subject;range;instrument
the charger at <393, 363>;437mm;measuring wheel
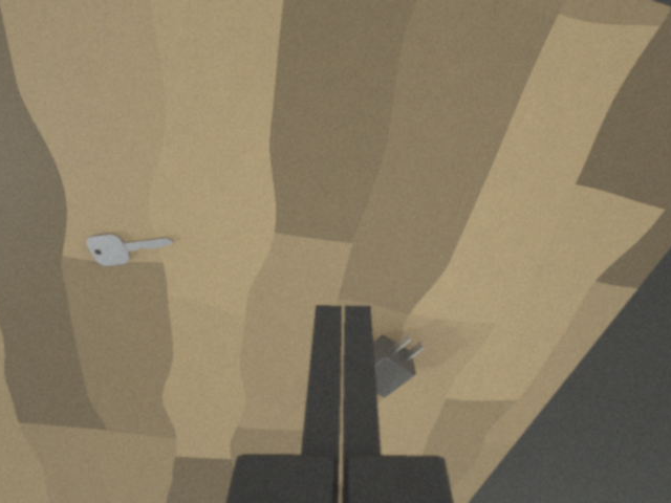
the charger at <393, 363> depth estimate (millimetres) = 437
